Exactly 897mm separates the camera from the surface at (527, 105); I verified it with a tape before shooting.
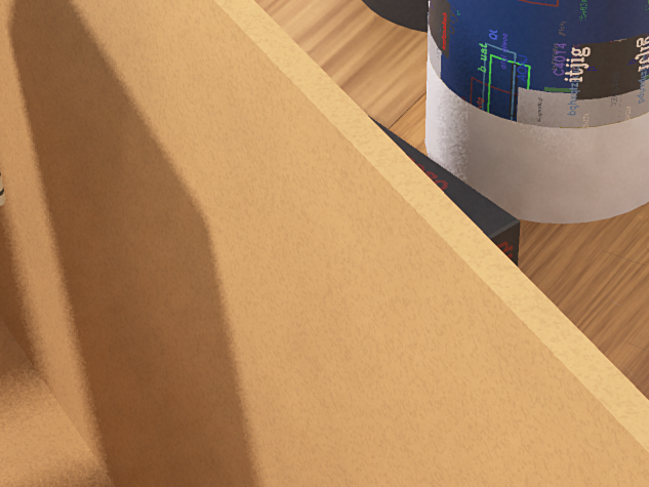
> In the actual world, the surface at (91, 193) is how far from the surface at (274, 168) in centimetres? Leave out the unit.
16.3
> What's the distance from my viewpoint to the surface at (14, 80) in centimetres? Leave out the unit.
75.1
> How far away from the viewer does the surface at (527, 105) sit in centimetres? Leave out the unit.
89.7
